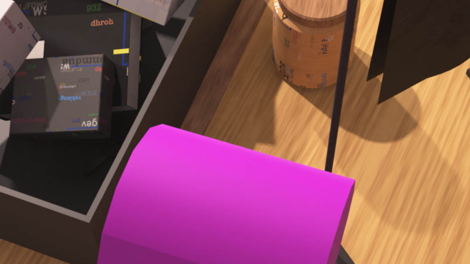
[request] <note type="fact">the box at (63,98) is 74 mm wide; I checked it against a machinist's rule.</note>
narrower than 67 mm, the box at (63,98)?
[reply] No.
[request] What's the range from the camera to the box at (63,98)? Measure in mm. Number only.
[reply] 685
